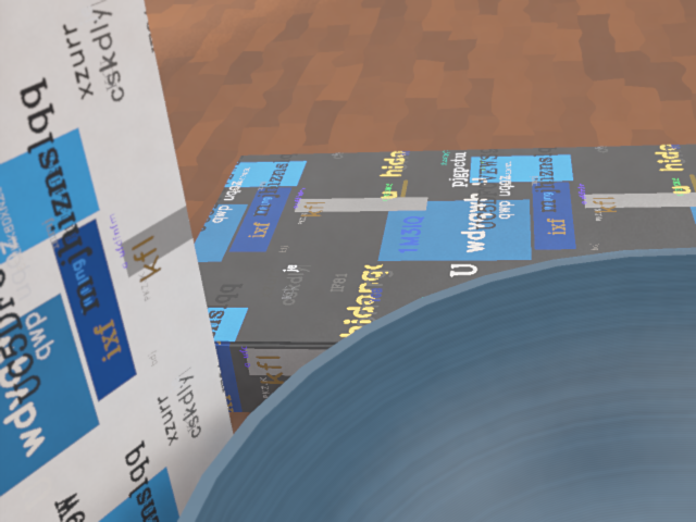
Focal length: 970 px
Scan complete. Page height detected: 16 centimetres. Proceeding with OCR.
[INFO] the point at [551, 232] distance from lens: 31 centimetres.
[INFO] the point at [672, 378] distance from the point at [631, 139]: 22 centimetres.
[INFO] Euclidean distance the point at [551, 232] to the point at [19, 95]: 21 centimetres.
